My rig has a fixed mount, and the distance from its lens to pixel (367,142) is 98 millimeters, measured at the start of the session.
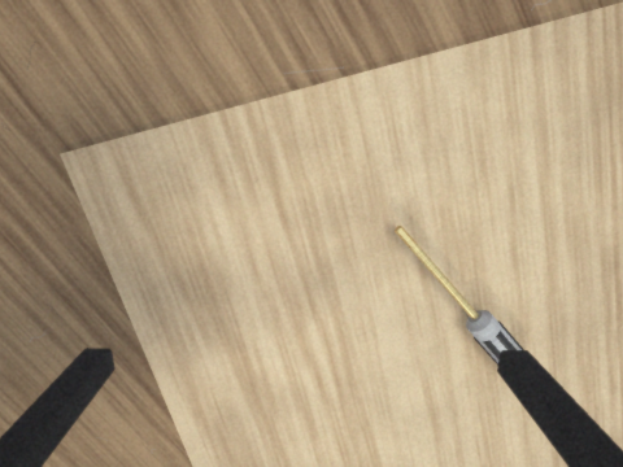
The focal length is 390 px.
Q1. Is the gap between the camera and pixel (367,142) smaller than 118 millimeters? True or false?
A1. true

